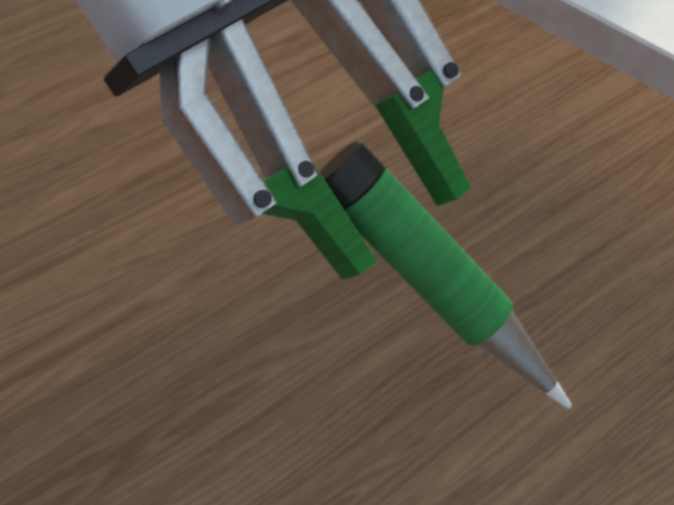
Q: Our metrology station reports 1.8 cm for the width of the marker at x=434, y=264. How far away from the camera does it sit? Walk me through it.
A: True size ~ 1.8 cm (from the question)
Opposite edges: (428, 304), (474, 261)
Size in the image = sqrt((474 - 428)**2 + (304 - 261)**2) = 63 px
Focal length ~ 1060 px
Depth = focal length * true size / size in the image = 1060 * 1.8 / 63 = 30.3 cm
